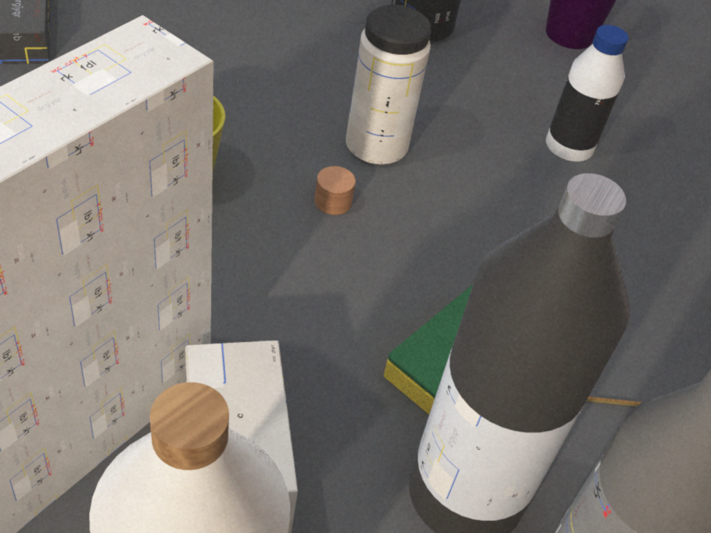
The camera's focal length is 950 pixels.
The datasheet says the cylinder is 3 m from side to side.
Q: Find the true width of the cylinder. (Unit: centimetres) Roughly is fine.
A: Roughly 3 centimetres. The 3 m figure must have the wrong number or unit.
